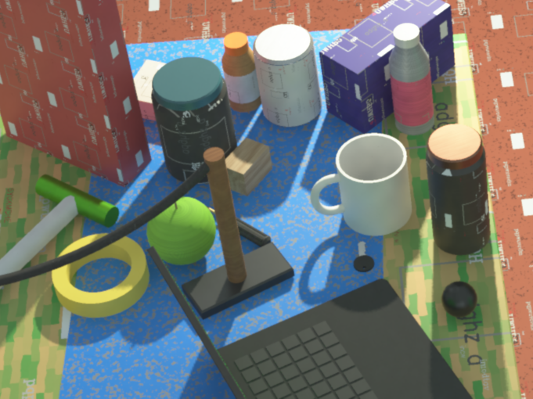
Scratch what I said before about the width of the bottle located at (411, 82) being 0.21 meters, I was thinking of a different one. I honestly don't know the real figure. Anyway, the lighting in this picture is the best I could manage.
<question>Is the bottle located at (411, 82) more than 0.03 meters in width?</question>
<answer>yes</answer>
